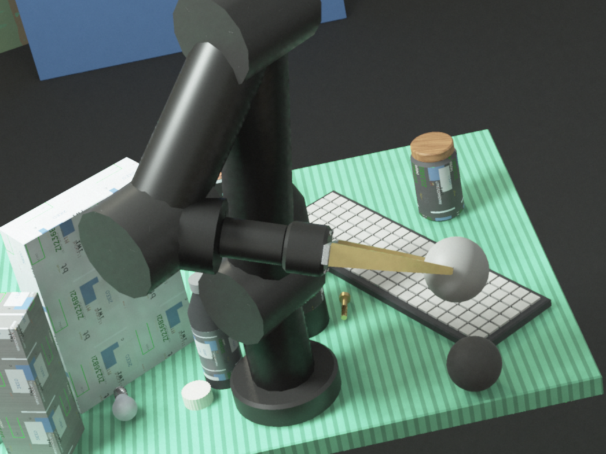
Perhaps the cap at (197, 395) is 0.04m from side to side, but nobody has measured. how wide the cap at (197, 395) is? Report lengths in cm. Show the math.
Distance from the camera: about 180.4 cm
Opposite edges: (182, 399), (211, 391)
Span in pixels = sqrt((211 - 182)^2 + (399 - 391)^2) = 30 px
Focal length: about 1470 px
Real span = distance from the camera * span in pixels / focal length = 180.4 * 30 / 1470 = 3.7 cm
